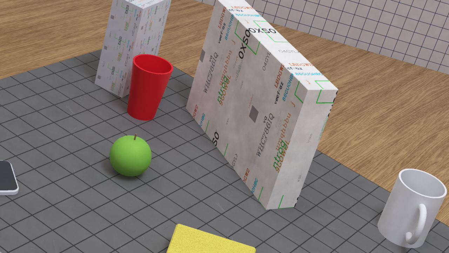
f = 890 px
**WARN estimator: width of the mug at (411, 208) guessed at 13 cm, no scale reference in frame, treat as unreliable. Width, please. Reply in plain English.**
About 7 cm across.

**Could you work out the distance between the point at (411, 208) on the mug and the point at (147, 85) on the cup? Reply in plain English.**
roughly 46 cm

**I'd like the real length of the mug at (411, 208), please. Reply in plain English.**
About 12 cm, I think.

